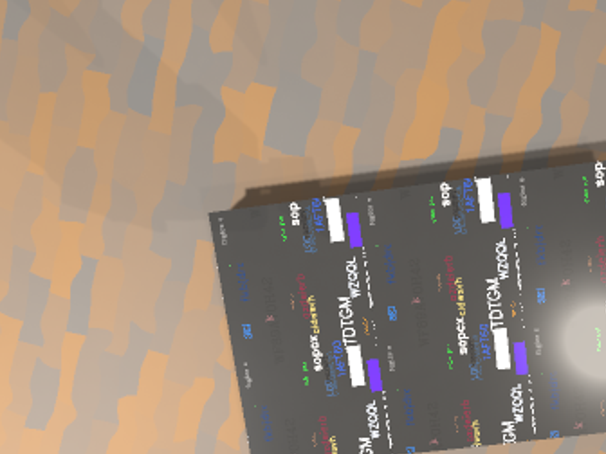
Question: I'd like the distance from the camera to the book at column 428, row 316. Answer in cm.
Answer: Approx. 35 cm.

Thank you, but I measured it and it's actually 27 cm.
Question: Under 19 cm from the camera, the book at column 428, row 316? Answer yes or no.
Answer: No.

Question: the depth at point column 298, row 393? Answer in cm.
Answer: Approx. 28 cm.

